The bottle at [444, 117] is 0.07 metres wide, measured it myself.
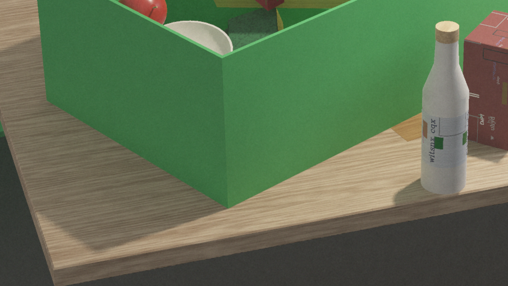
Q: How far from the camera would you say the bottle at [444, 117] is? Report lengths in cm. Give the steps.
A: True size: about 7.0 cm, as given
Edge pixels: (422, 107), (468, 108)
Apparent size = sqrt((468 - 422)^2 + (108 - 107)^2) = 46 px
Focal length: about 1790 px
Distance from the camera = focal length * true size / apparent size = 1790 * 7.0 / 46 = 272.4 cm
